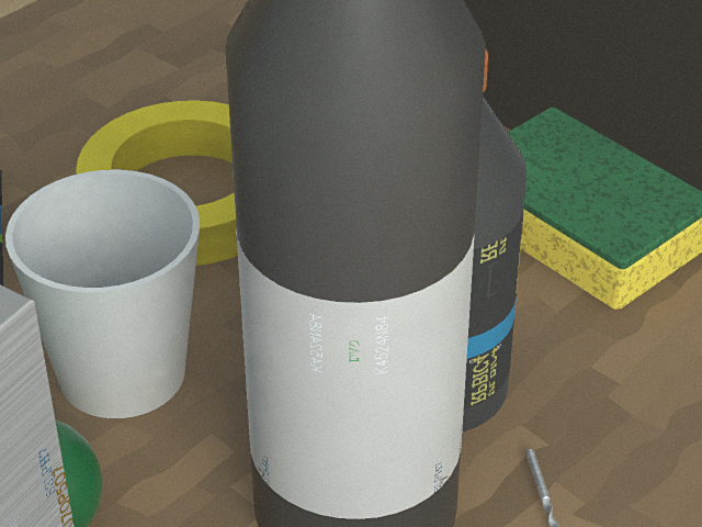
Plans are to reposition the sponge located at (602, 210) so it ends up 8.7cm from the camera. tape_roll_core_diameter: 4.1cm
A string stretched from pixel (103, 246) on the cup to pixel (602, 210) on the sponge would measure 24.5cm.
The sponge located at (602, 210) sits 79.2cm from the camera.
